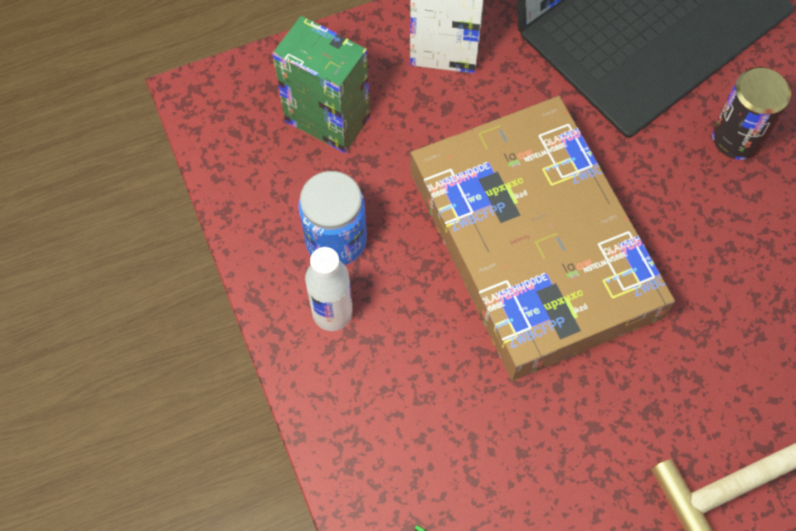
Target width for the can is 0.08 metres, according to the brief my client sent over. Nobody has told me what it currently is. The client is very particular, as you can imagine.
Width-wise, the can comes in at 0.06 metres.
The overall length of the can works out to 0.13 metres.
